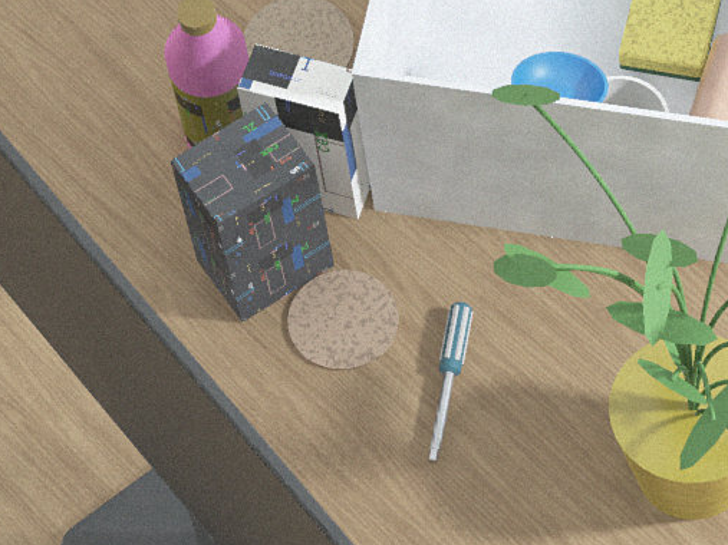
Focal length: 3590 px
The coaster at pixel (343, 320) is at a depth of 9.4 feet.
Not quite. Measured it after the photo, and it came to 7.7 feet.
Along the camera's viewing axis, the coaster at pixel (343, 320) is 7.7 feet out.
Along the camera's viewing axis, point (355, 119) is 7.6 feet out.
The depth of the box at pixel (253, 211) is 7.4 feet.
